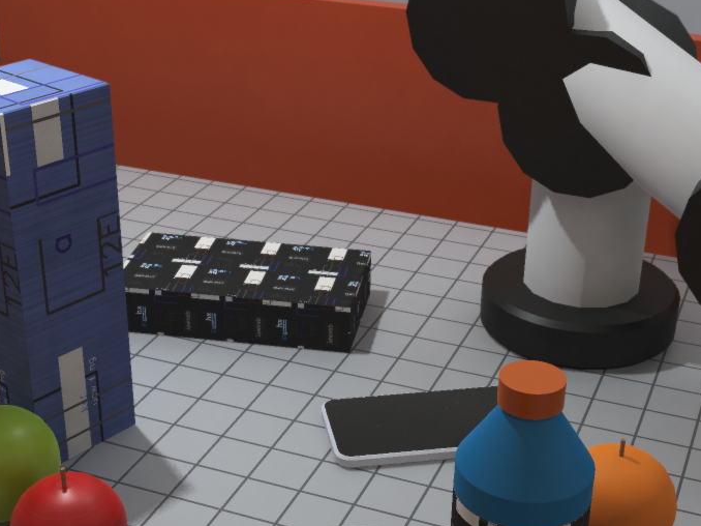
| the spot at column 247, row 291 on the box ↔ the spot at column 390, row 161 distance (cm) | 35 |
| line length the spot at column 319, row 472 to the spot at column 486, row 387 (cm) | 13.9 |
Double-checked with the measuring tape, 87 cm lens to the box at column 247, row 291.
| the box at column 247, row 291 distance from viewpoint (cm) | 87 |
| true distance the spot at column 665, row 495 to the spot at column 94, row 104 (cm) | 37 |
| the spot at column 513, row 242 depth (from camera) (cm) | 104.3 |
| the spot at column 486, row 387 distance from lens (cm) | 81.2 |
